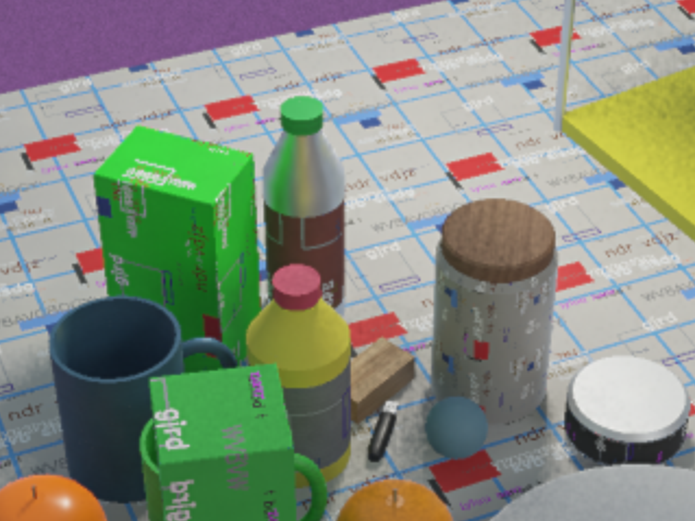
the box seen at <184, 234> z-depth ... 117 centimeters
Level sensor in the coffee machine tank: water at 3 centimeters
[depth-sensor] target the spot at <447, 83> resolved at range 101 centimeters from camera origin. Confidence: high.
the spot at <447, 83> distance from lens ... 101 centimeters
